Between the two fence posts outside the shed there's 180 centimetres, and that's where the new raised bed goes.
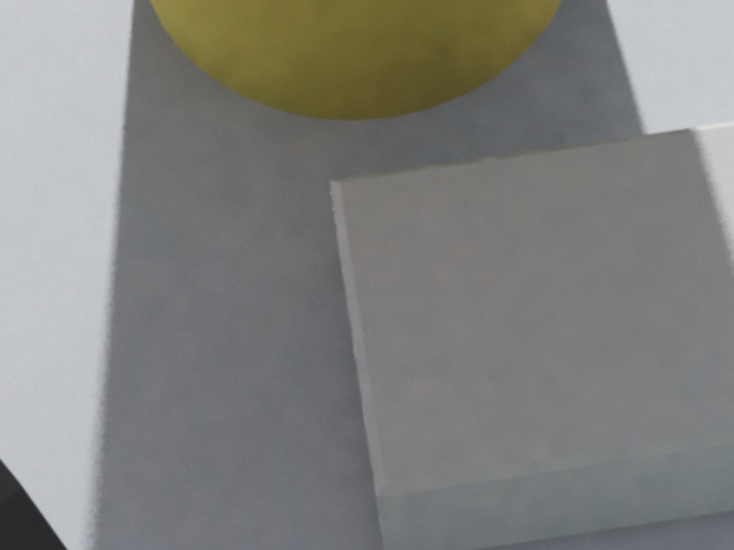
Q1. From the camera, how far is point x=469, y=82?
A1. 50.1 centimetres

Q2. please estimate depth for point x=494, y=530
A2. 46.7 centimetres

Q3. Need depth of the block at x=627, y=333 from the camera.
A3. 46 centimetres

